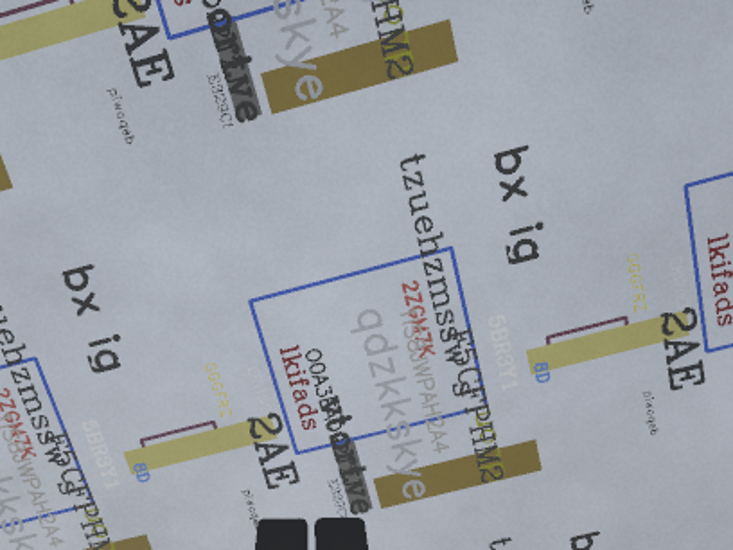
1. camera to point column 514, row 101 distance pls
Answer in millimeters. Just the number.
152
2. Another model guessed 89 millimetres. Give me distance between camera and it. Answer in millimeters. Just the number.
152
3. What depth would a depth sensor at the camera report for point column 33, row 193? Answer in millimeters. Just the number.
146
